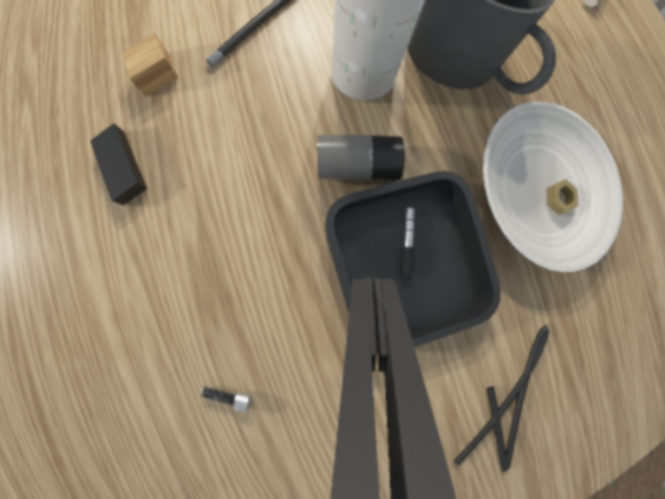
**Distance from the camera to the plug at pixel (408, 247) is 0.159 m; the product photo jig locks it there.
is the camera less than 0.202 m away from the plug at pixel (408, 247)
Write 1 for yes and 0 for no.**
1

